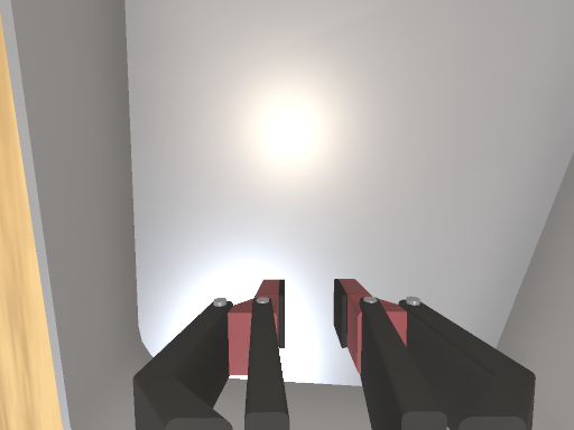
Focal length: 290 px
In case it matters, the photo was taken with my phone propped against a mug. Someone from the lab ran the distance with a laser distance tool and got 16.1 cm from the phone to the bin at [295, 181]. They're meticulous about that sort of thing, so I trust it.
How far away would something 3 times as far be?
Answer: 48.3 cm
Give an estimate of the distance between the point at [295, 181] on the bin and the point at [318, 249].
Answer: 4.3 cm
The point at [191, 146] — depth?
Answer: 15.3 cm
